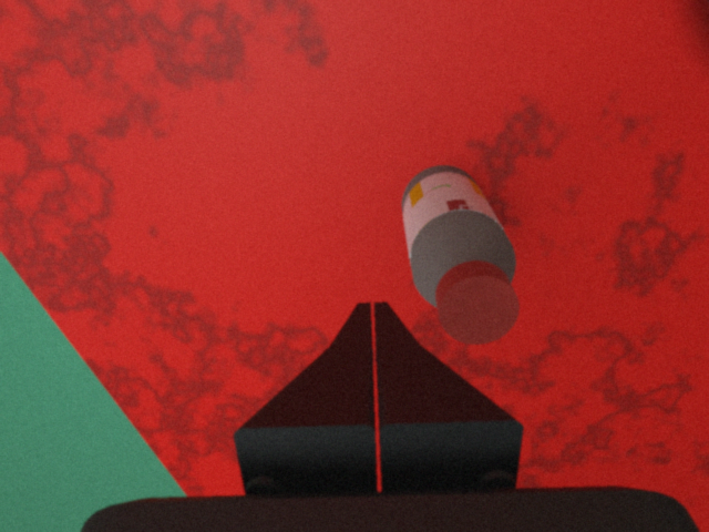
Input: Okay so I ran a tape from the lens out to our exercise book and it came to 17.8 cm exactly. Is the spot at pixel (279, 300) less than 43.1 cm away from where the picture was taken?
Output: yep
